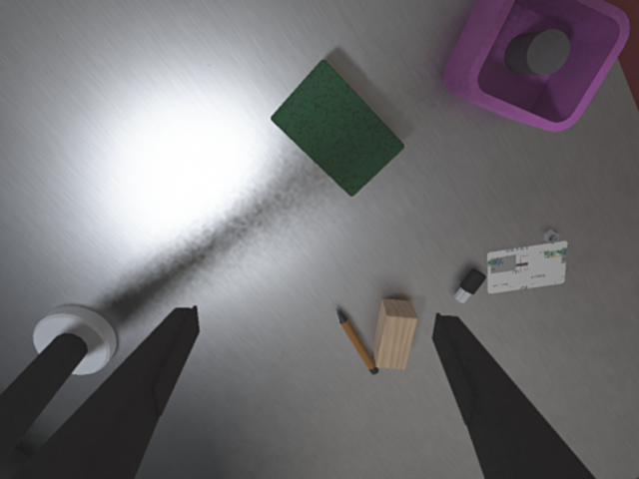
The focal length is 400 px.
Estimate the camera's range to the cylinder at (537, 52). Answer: 32.4 centimetres or so.
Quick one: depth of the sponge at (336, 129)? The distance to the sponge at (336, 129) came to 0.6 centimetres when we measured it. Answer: That 0.6 centimetres doesn't fit this picture. I'd estimate 36.3 centimetres.
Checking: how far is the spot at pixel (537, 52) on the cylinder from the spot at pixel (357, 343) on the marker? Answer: Looks like 34.5 centimetres.
